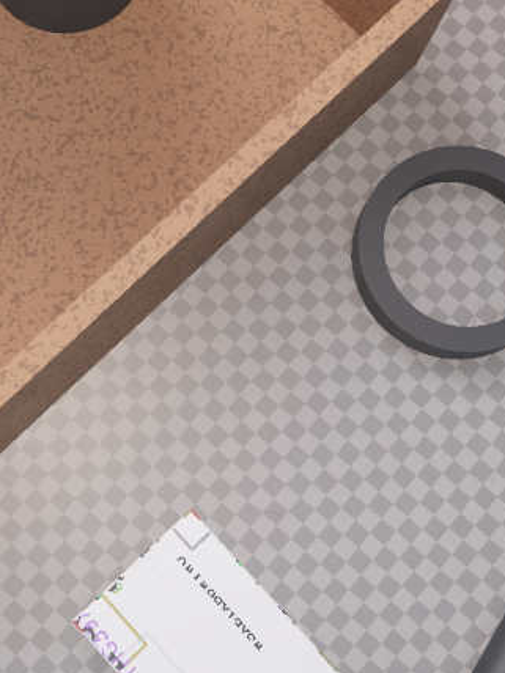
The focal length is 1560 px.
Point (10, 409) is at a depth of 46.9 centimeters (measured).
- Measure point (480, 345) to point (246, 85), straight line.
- 12.4 centimeters
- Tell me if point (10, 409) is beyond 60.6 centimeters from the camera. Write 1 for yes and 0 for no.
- 0
